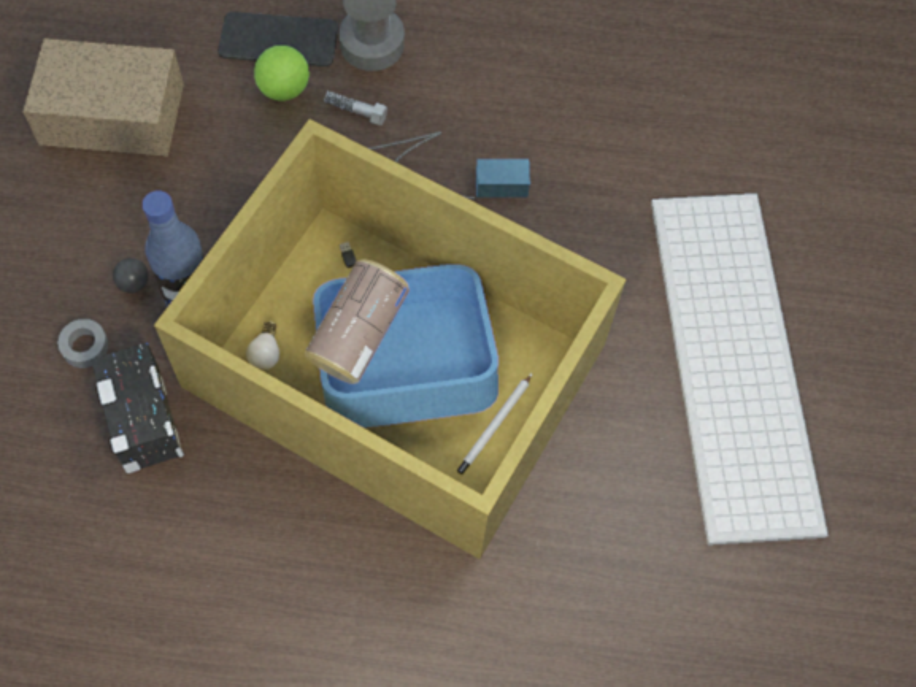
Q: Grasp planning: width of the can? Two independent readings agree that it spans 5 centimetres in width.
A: 5 centimetres
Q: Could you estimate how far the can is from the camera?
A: 109 centimetres
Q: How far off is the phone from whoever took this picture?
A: 138 centimetres
